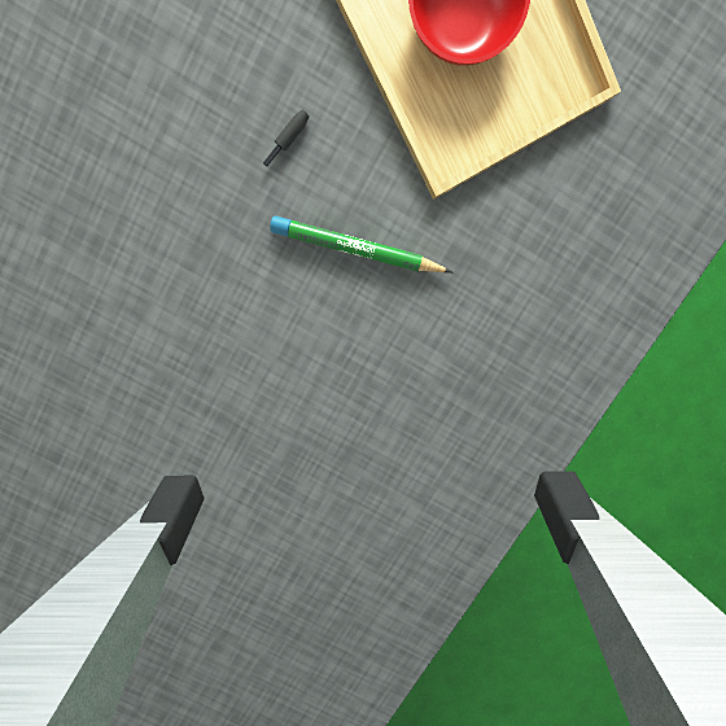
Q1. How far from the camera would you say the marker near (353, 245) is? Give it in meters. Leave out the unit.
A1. 0.308

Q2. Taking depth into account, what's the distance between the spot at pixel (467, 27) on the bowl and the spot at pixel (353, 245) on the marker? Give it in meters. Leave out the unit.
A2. 0.175

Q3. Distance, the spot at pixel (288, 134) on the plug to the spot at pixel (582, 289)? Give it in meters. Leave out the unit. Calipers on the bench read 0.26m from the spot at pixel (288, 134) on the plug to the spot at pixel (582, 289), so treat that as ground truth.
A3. 0.26

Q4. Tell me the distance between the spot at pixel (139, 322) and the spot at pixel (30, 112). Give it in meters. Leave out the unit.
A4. 0.172

